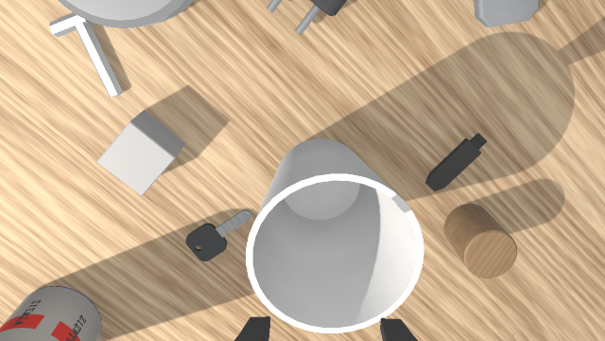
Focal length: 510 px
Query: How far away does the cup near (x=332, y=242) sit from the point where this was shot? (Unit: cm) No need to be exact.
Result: 29 centimeters.
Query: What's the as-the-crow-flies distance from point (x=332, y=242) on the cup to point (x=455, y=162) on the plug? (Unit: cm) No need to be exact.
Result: 9 centimeters.
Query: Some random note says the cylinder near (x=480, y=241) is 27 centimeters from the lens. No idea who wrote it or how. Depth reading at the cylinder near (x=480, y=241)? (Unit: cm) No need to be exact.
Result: 29 centimeters.
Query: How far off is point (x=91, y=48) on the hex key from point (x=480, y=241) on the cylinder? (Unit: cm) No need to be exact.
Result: 24 centimeters.
